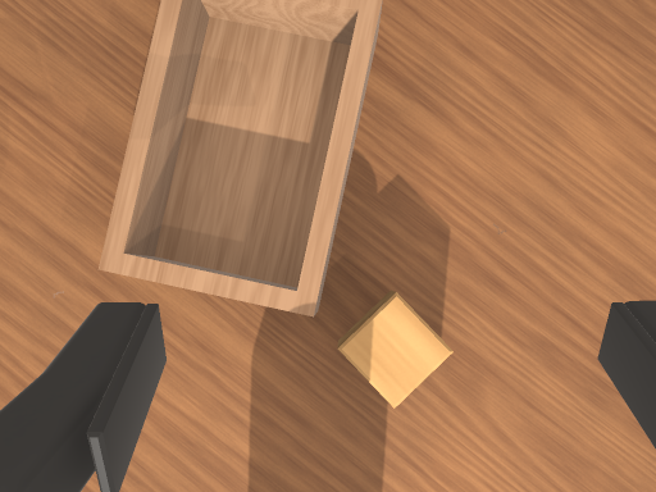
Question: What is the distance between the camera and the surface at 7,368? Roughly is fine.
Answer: Approximately 23 cm

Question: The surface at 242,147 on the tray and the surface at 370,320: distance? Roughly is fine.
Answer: Approximately 8 cm

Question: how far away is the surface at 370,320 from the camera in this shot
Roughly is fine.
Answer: Approximately 20 cm

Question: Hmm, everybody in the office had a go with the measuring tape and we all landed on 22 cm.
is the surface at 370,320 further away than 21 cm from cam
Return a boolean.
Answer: True

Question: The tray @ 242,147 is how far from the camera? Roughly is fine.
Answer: Approximately 25 cm

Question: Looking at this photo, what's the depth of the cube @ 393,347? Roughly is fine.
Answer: Approximately 22 cm

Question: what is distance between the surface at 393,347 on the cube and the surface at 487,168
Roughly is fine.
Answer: Approximately 9 cm

